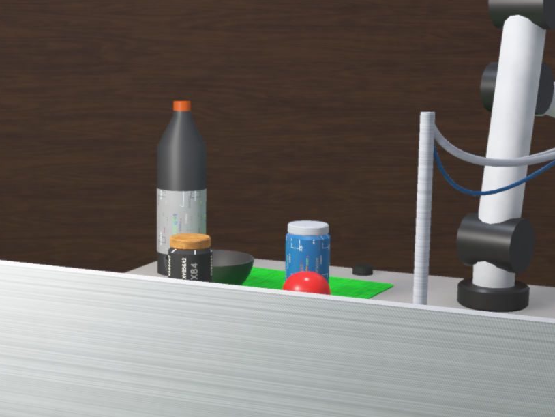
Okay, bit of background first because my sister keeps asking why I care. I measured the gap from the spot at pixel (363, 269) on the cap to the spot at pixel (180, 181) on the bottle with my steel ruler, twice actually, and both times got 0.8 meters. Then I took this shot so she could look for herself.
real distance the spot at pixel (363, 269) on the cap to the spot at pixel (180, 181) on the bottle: 0.8 meters
